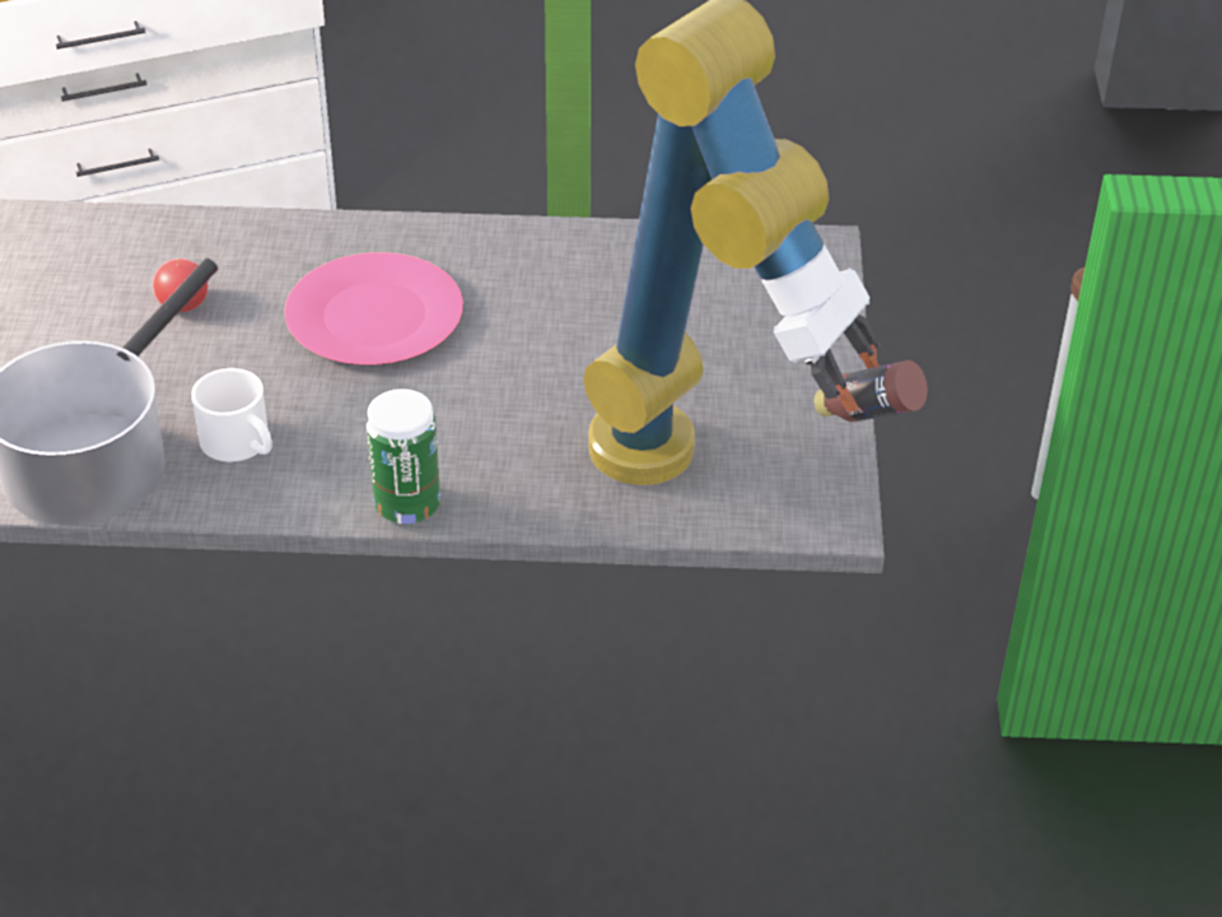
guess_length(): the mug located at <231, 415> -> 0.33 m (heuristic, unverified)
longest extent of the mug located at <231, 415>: 0.11 m
